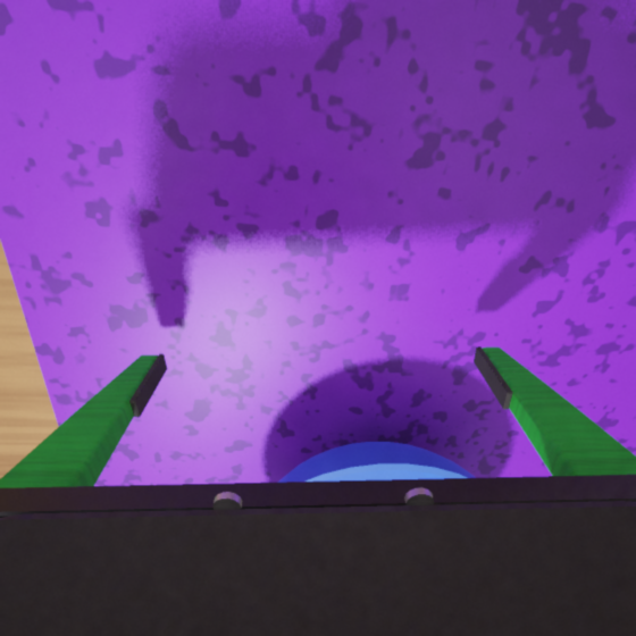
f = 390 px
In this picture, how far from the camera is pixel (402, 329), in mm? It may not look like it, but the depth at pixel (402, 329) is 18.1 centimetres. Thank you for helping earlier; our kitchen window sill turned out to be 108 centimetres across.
It's 181mm away.

